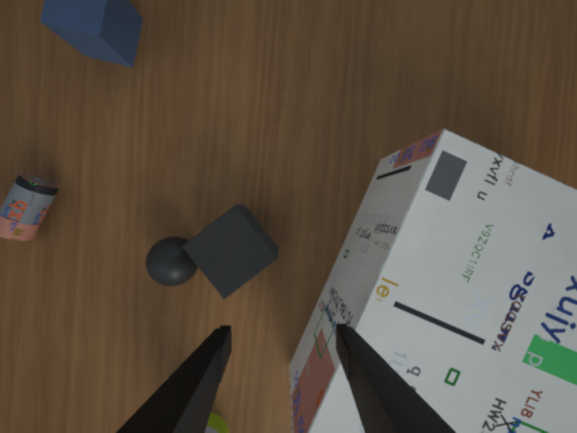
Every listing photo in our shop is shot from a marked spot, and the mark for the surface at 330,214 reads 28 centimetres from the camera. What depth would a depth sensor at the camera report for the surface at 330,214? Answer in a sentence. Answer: Relative to the camera, the surface at 330,214 sits at a depth of 28 centimetres.
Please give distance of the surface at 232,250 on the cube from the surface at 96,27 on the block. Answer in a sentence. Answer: A straight line from the surface at 232,250 on the cube to the surface at 96,27 on the block would be 21.8 centimetres long.
